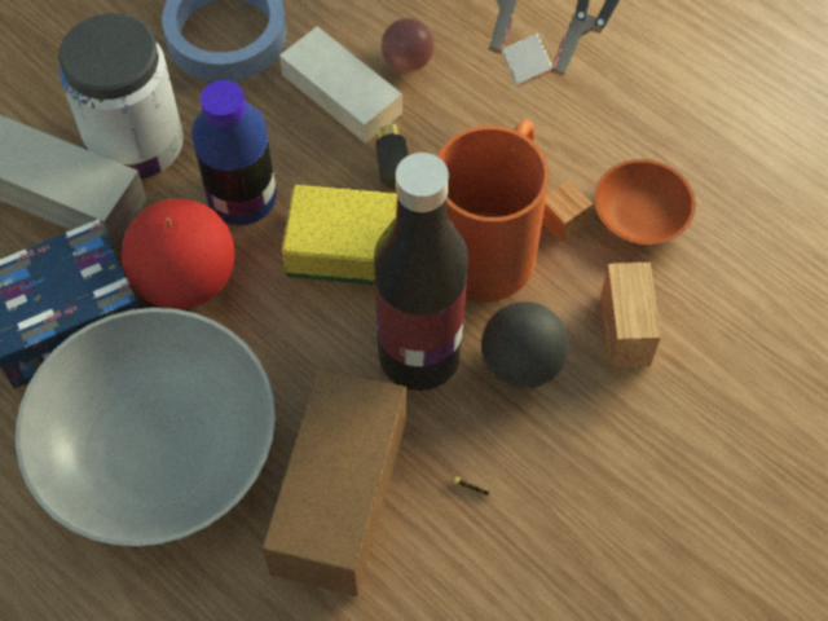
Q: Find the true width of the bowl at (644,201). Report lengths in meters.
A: roughly 0.075 metres
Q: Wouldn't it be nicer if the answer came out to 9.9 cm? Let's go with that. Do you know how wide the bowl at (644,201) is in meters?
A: roughly 0.075 metres
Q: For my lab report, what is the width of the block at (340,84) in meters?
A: roughly 0.046 metres
